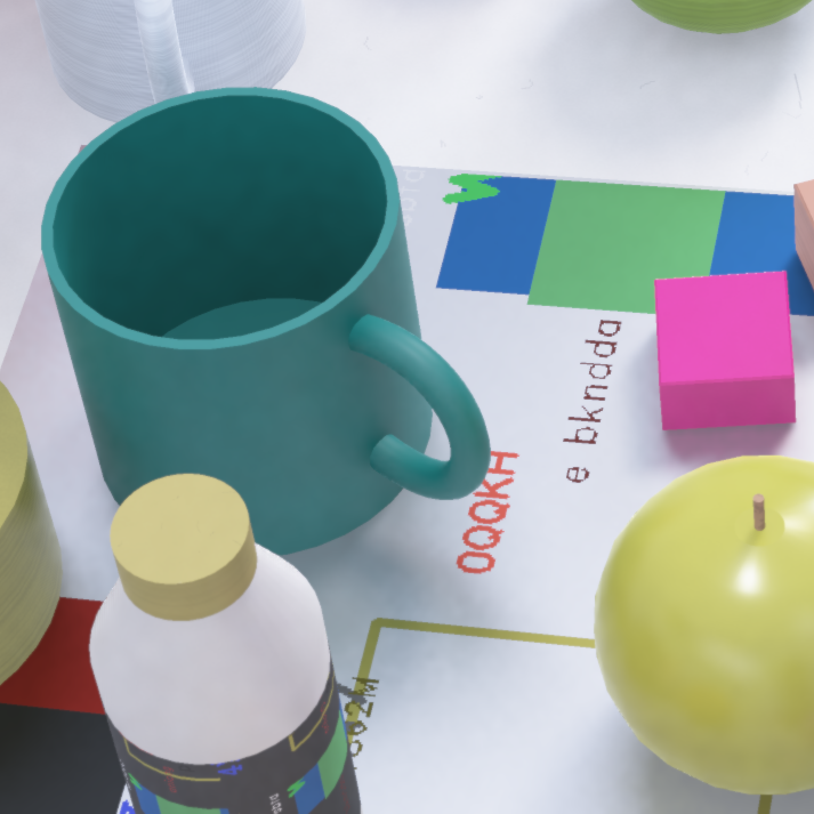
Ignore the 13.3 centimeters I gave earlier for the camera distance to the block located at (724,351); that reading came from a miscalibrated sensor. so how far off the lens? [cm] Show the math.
Physical size: about 3.4 cm
Edge pixels: (658, 354), (791, 346)
Size in pixels = sqrt((791 - 658)^2 + (354 - 346)^2) = 133 px
Focal length: about 3420 px
Depth = focal length * physical size / size in pixels = 3420 * 3.4 / 133 = 87.4 cm
